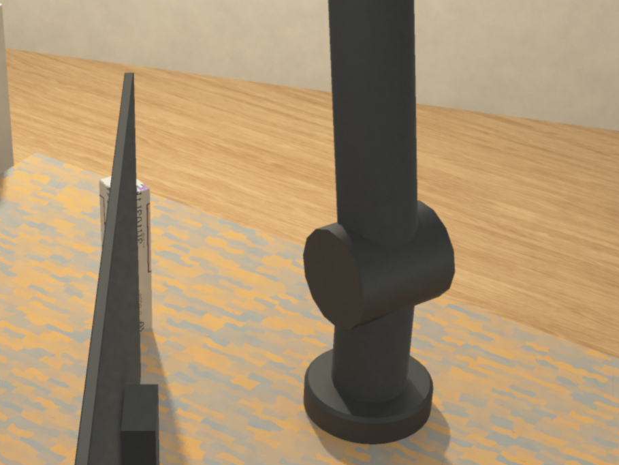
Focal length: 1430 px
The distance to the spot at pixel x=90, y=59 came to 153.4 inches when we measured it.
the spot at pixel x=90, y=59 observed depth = 153.4 inches
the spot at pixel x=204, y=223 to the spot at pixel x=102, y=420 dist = 37.7 inches
